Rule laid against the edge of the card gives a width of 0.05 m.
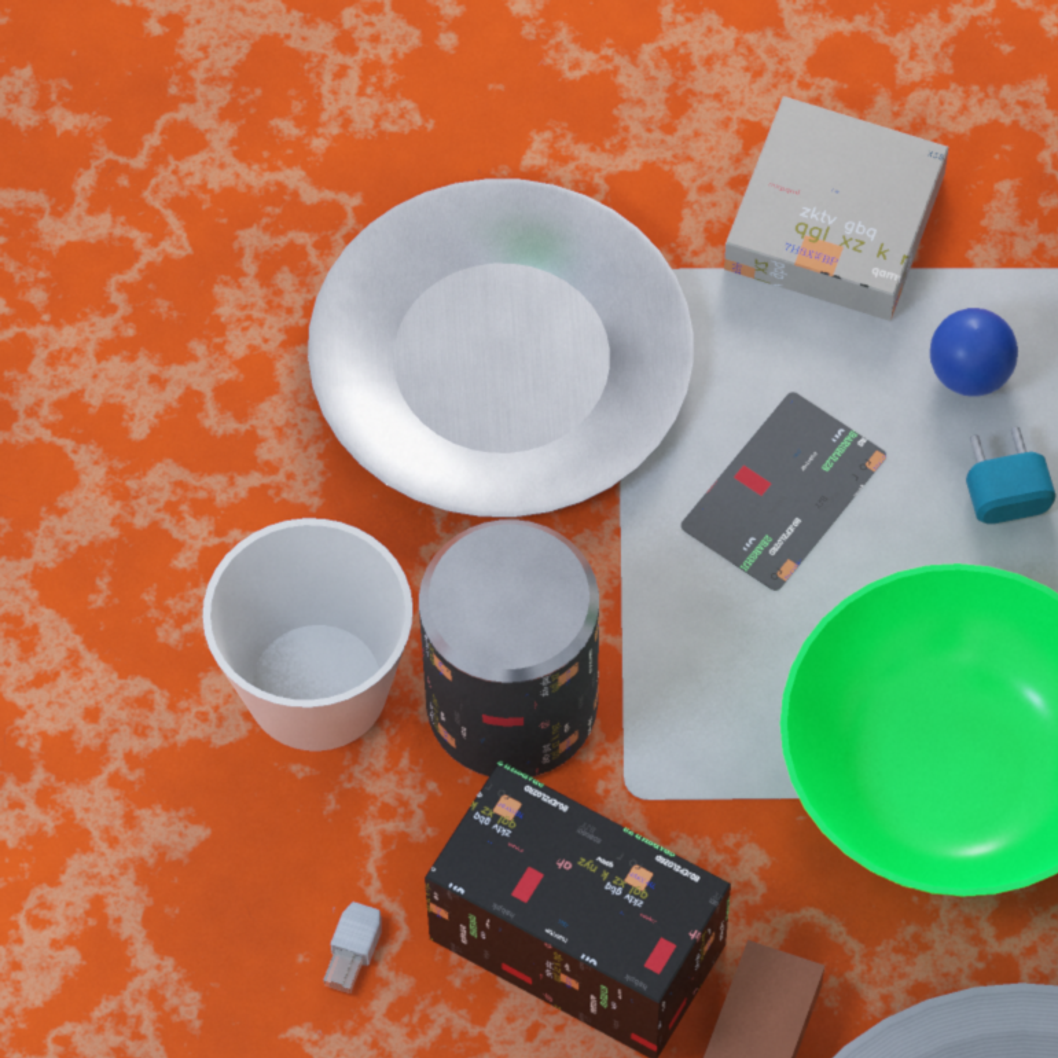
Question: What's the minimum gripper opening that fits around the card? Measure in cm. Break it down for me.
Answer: Actual size ≈ 5.0 cm (your figure)
There's nothing to calculate: the width is 5.0 cm.
